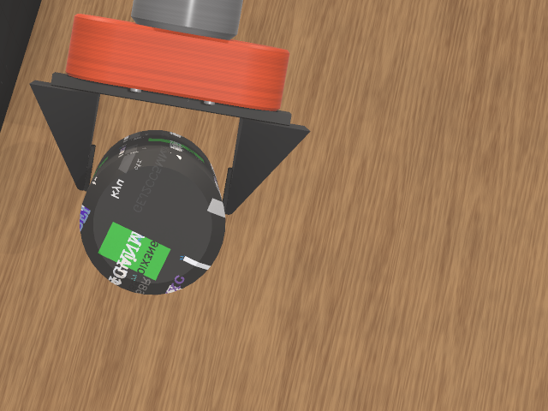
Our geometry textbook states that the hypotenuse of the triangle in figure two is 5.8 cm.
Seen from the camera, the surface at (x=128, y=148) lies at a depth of 75.5 cm.
